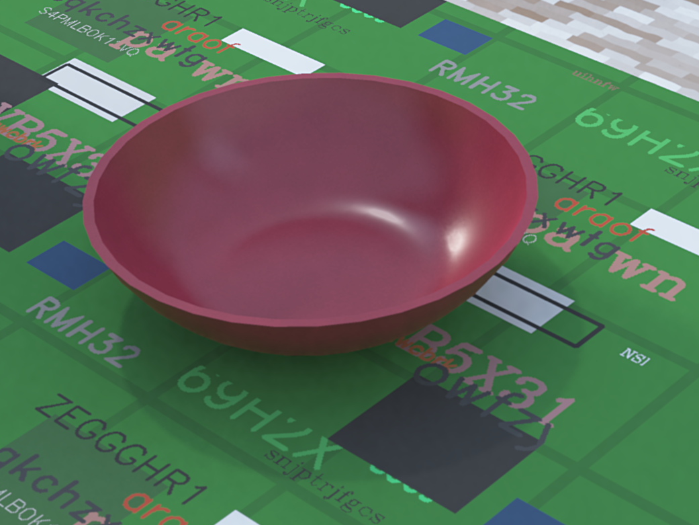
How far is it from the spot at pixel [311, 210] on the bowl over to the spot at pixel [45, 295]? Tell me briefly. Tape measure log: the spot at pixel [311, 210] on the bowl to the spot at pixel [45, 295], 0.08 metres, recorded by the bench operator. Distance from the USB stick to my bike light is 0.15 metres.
It's 0.08 metres.
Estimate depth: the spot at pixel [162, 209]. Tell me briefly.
That's 0.57 metres.
